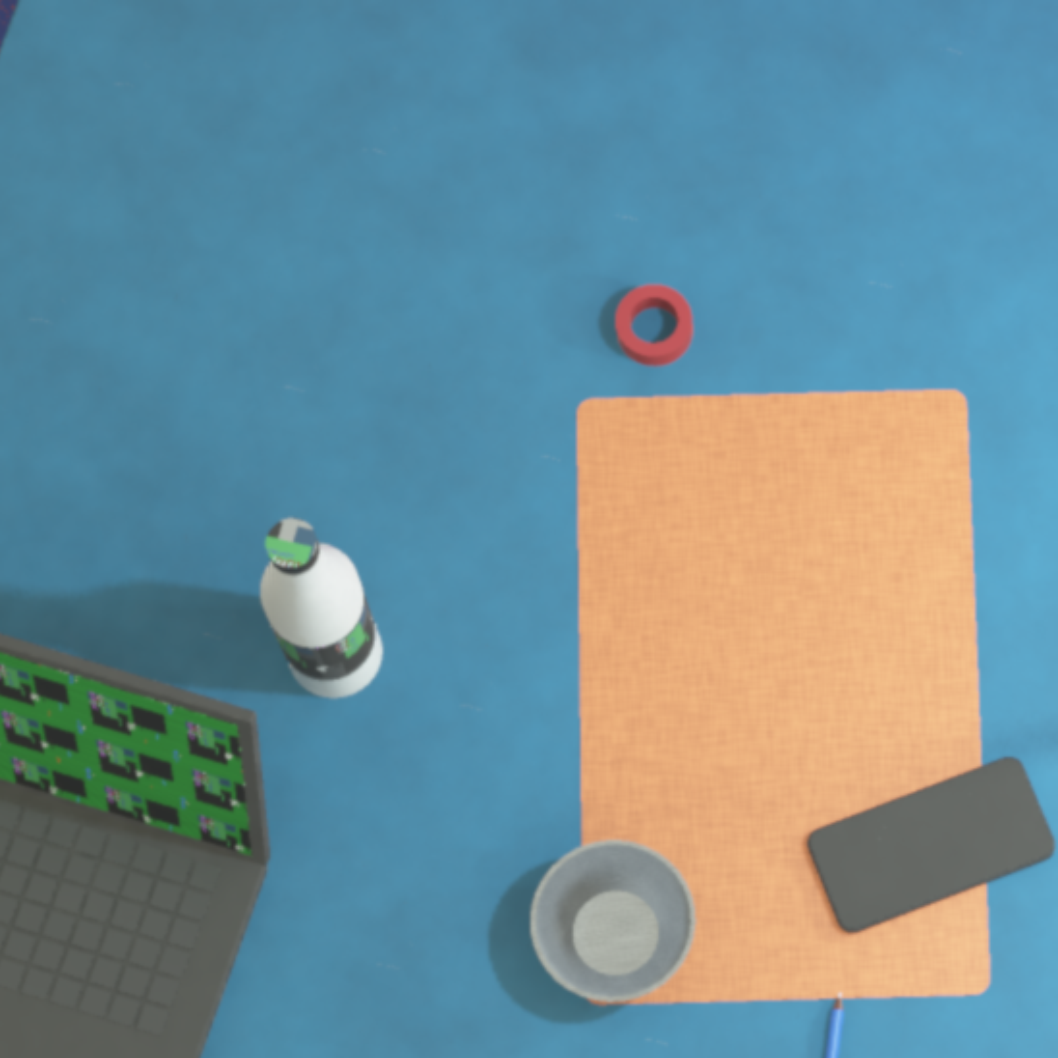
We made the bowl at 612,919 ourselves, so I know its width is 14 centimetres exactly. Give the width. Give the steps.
Physical span = 14.0 cm (as stated)
So the width is 14.0 cm.
